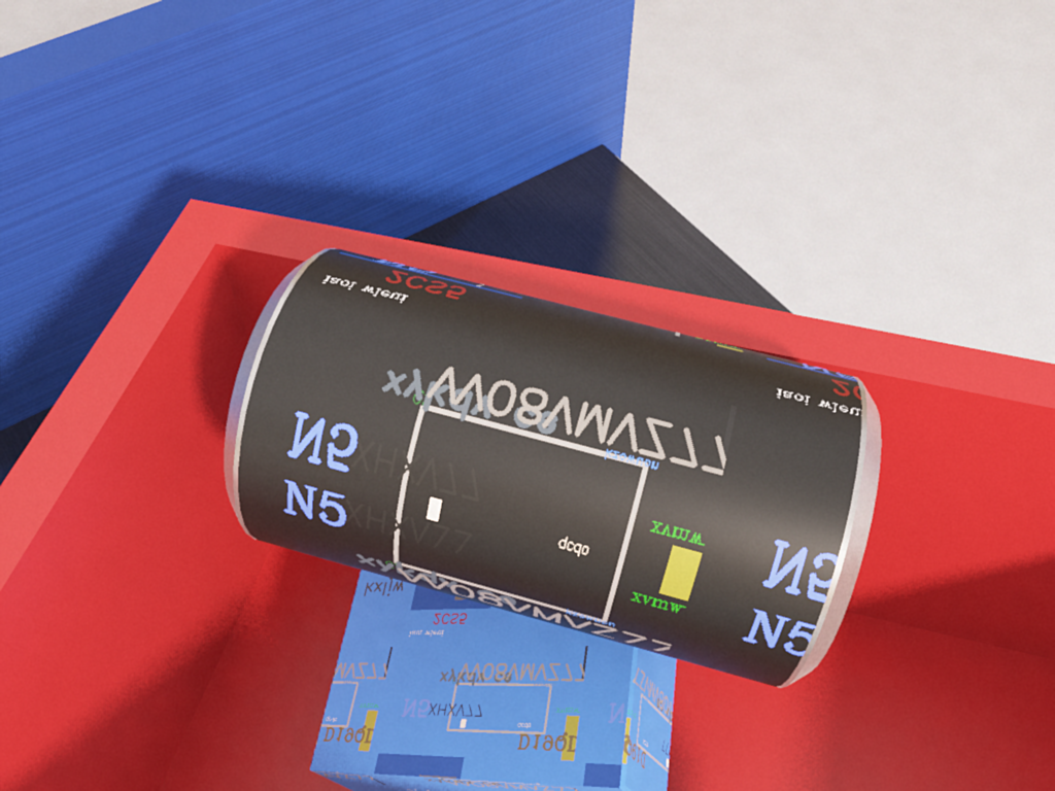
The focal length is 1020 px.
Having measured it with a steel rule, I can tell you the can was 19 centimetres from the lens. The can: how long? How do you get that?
Depth = 19.0 cm, as given
Opposite edges: (234, 386), (866, 544)
Apparent size = √((866 − 234)² + (544 − 386)²) = 651 px
Actual size = depth × apparent size / focal length = 19.0 × 651 / 1020 = 12.1 cm
